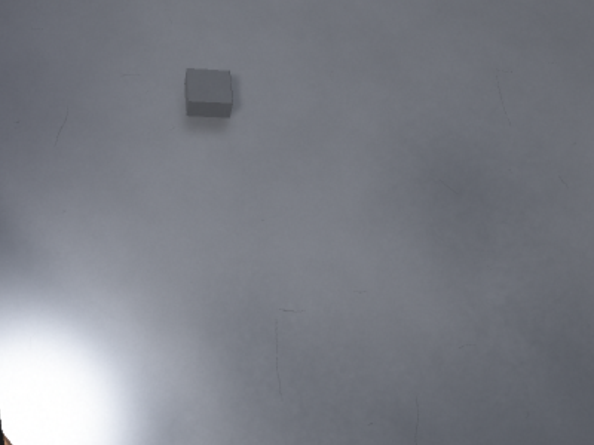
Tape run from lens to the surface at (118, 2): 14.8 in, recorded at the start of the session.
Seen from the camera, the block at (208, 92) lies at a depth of 13.4 in.
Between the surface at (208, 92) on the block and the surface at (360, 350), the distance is 6.2 in.
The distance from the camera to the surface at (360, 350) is 11.9 in.
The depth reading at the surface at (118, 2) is 14.8 in.
